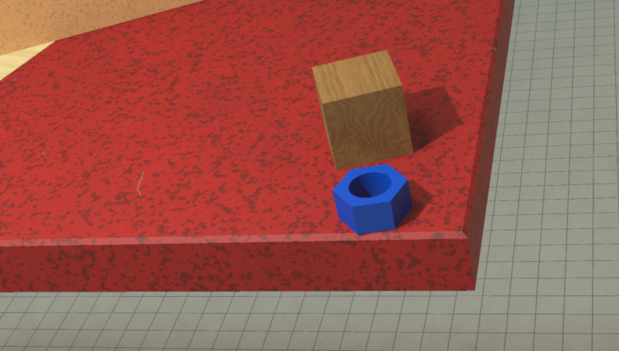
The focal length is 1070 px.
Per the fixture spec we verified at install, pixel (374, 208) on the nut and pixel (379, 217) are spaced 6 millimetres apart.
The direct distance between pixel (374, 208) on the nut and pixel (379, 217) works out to 6 millimetres.
